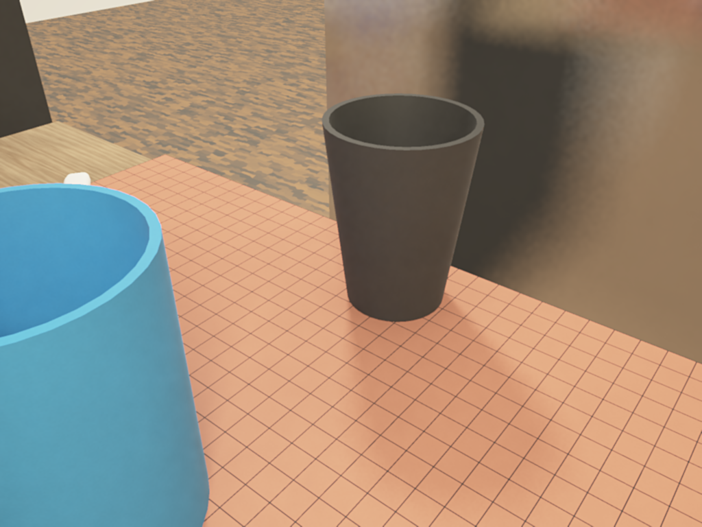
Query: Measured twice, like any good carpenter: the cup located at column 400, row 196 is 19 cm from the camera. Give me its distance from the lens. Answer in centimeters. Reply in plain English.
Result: 19 cm.
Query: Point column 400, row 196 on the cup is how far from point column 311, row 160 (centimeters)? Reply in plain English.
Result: I get 158 cm.
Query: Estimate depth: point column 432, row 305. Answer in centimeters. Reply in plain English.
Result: It's 22 cm away.
